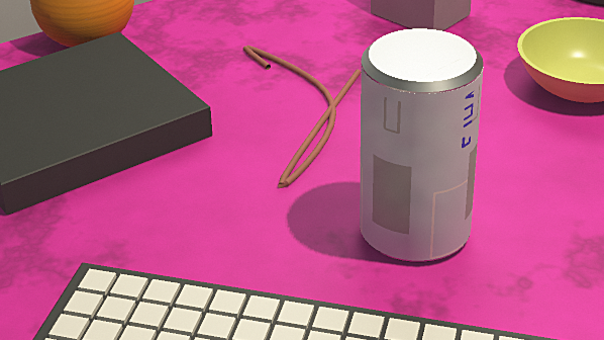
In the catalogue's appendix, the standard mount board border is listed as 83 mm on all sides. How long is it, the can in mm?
~133 mm.
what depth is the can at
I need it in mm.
~612 mm.
